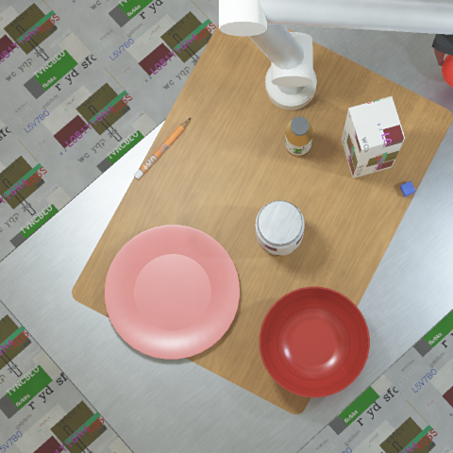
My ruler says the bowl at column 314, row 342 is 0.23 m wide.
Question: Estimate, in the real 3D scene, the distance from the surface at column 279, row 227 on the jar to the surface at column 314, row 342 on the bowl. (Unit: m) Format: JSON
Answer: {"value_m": 0.27}

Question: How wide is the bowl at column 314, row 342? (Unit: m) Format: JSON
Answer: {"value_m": 0.23}

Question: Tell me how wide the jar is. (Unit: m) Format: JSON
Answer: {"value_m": 0.1}

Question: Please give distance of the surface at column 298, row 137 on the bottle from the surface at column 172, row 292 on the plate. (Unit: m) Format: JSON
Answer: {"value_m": 0.43}

